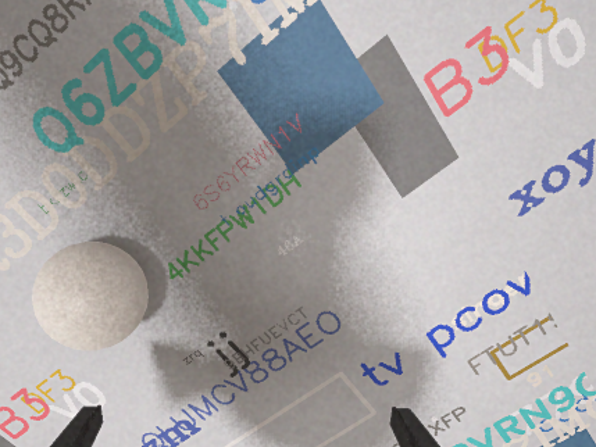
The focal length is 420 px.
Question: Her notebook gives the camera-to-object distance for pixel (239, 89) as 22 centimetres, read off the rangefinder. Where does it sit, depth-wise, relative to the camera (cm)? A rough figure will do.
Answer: 22 centimetres.

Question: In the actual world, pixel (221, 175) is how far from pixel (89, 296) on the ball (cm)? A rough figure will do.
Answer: 9 centimetres

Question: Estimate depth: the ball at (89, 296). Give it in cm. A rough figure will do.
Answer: 18 centimetres.

